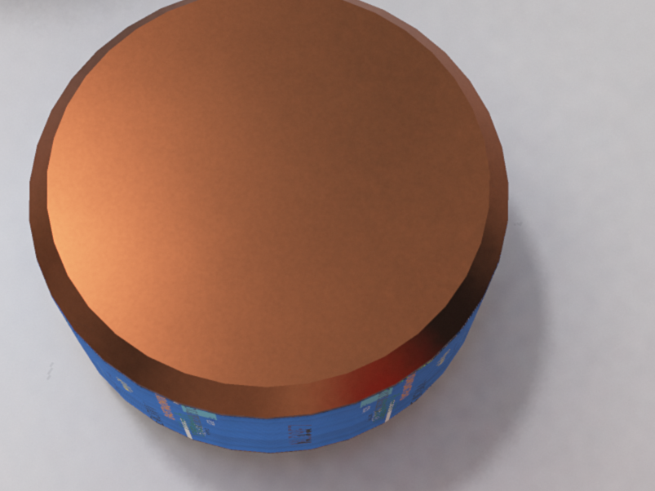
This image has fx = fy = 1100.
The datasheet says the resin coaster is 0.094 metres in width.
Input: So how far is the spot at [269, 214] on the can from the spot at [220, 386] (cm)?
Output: ~3.1 centimetres.
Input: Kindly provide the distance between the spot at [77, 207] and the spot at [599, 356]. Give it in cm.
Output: ~10.5 centimetres.
